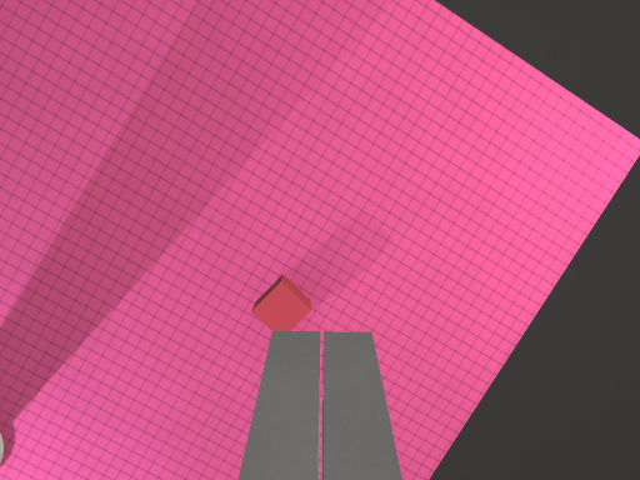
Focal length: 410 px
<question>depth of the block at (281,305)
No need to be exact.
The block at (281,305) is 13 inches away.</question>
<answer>13 inches</answer>
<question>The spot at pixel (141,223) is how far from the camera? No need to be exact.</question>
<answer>14 inches</answer>
